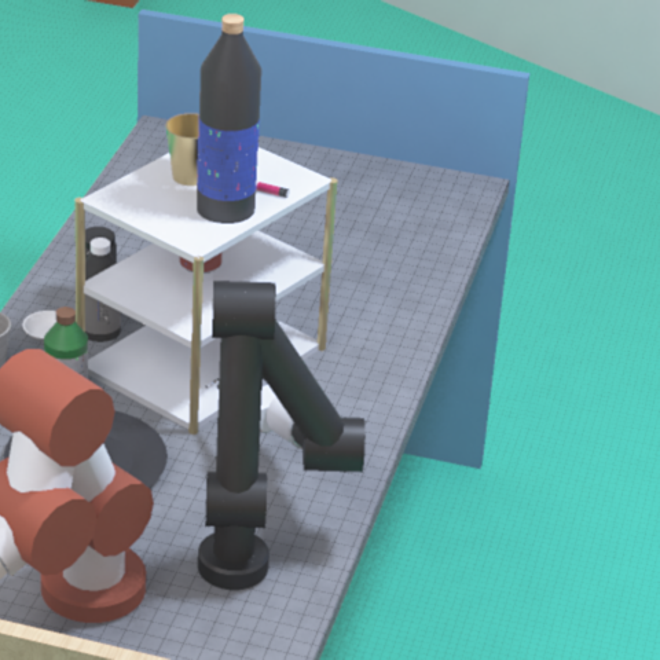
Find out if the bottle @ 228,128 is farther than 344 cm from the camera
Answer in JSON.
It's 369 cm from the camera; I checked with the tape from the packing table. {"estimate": true}
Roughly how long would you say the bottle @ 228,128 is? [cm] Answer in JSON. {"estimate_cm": 37}
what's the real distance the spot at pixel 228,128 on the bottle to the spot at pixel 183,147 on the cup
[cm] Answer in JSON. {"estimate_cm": 17}
